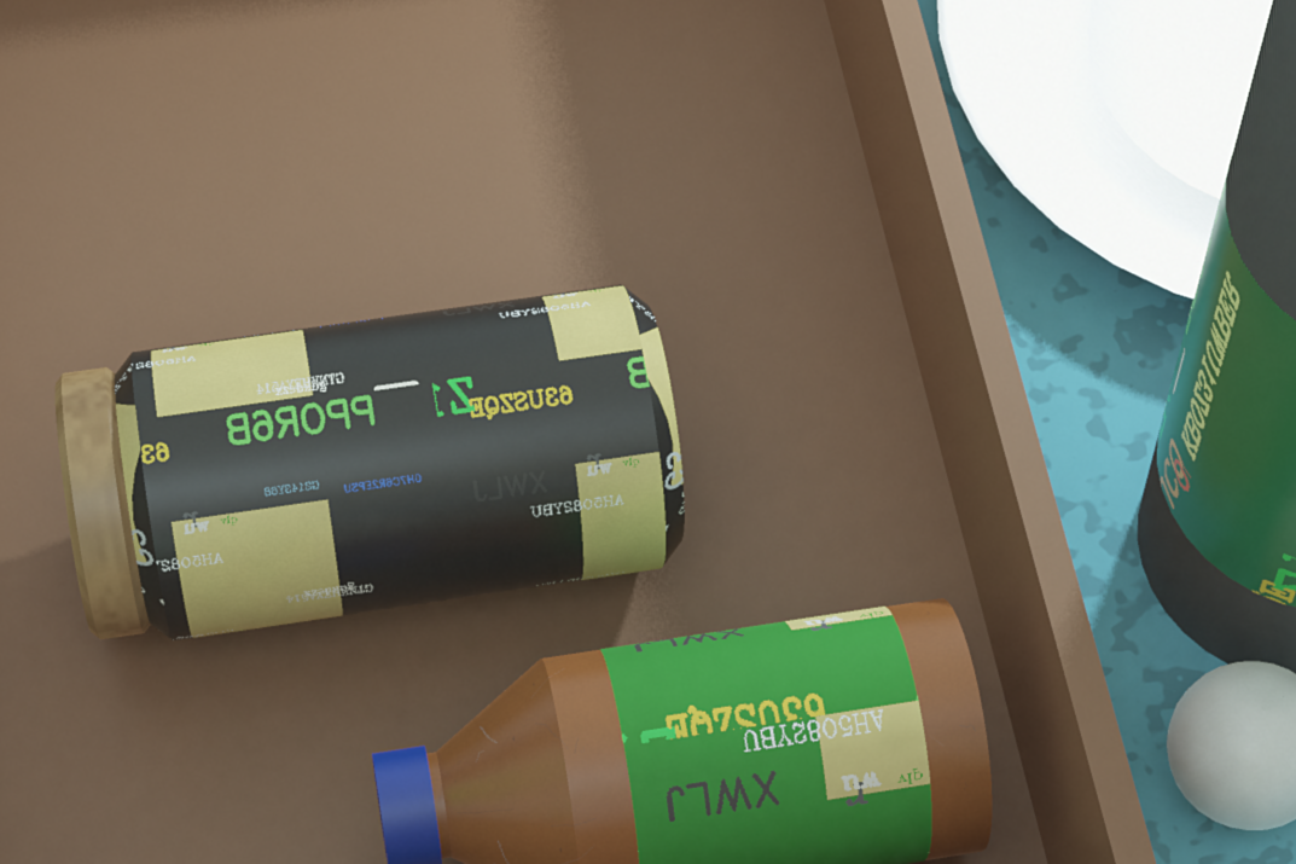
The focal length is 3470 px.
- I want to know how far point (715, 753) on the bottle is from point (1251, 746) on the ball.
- 0.137 m
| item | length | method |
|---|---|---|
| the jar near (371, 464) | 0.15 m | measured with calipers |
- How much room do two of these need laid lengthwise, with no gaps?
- 0.3 m
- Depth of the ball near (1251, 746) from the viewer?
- 0.849 m
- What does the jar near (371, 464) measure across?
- 0.072 m
